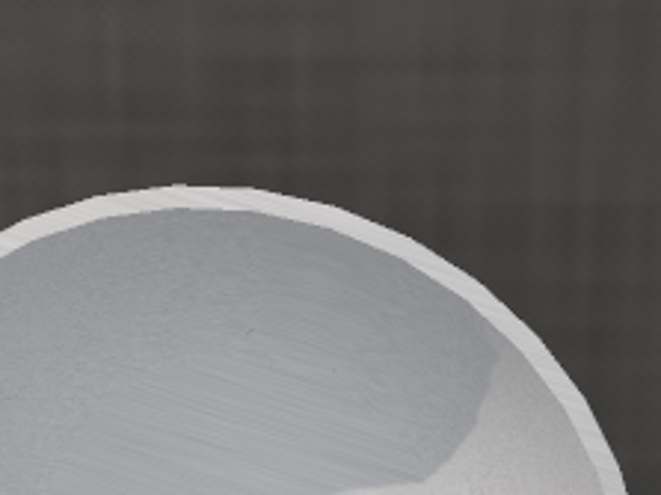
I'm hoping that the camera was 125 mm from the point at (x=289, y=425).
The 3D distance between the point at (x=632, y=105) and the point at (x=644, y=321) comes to 35 mm.
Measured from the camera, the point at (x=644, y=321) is 171 mm away.
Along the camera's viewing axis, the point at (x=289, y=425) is 173 mm out.
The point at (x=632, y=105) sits 167 mm from the camera.
